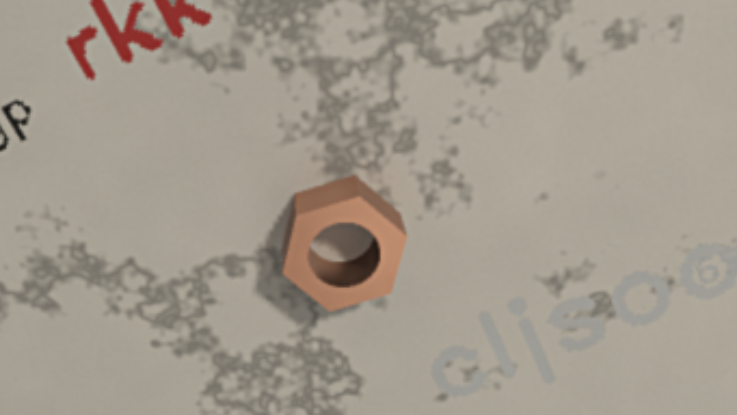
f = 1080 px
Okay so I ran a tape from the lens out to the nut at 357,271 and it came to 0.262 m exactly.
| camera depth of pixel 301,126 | 0.254 m |
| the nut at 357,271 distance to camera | 0.262 m |
